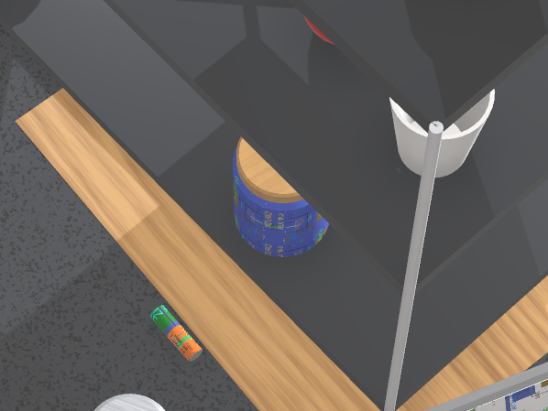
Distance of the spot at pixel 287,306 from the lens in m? Looks like 1.7 m.
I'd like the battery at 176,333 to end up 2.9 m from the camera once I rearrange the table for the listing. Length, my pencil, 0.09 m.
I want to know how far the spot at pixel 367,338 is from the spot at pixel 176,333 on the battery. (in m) The distance is about 0.15 m.
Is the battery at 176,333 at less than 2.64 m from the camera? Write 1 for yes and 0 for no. 1
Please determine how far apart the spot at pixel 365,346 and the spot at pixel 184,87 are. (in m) I'd say 0.27 m.
